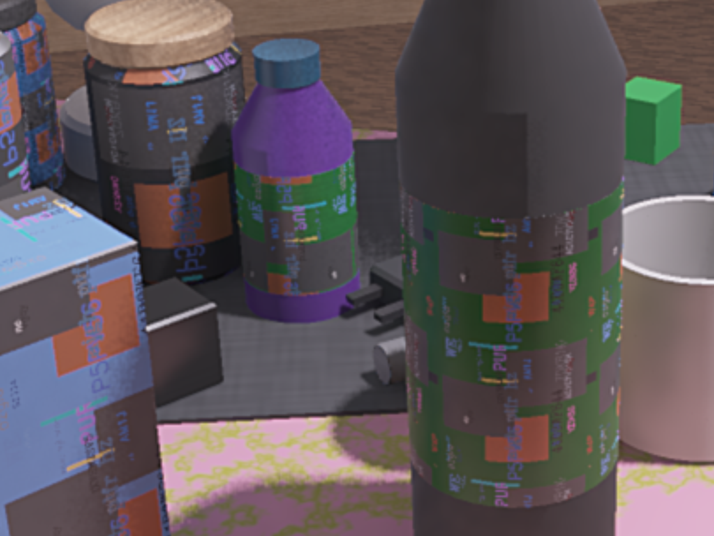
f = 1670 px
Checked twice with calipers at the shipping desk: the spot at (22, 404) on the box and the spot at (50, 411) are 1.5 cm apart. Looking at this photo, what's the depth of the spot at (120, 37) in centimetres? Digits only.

98

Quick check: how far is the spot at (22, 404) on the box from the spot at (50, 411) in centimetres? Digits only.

1.5

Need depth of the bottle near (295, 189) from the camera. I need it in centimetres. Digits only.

96.1

